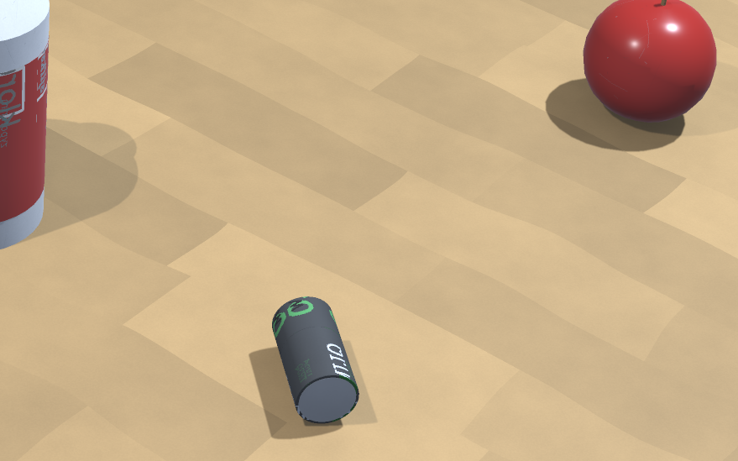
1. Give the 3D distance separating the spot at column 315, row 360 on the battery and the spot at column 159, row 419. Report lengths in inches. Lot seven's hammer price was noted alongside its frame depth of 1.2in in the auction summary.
2.6in
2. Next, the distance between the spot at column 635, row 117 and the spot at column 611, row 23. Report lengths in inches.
2in
